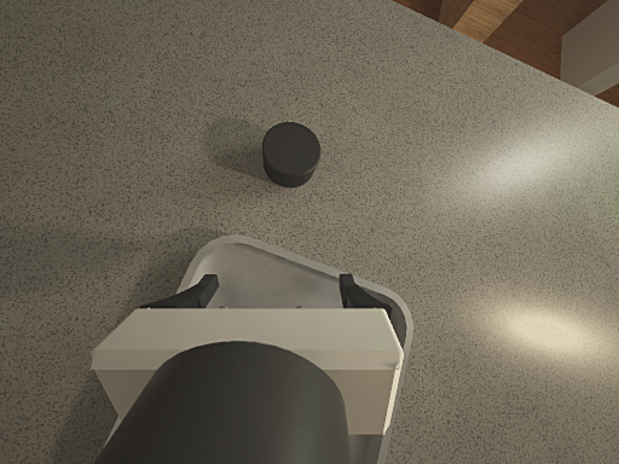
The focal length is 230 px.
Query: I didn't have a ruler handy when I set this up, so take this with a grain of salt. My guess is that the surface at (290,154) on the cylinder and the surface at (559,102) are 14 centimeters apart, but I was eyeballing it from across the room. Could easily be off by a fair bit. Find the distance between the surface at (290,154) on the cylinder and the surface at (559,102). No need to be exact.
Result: 40 centimeters
